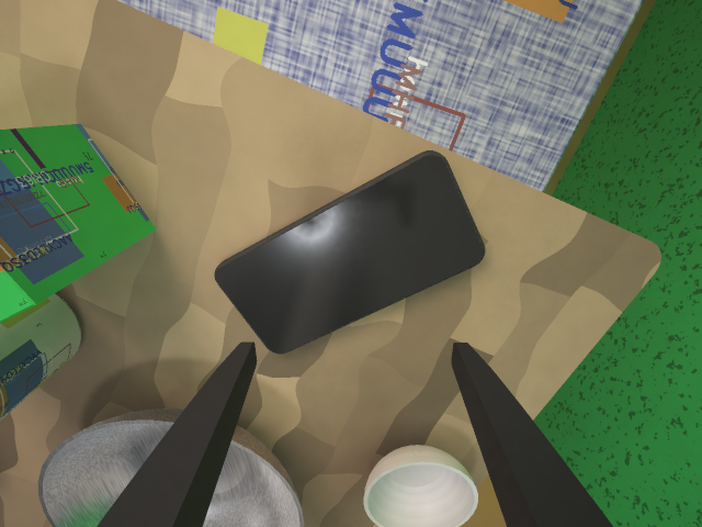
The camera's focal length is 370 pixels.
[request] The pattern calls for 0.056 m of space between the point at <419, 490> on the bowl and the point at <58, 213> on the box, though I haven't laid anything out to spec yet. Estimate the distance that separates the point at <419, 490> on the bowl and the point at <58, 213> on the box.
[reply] 0.325 m
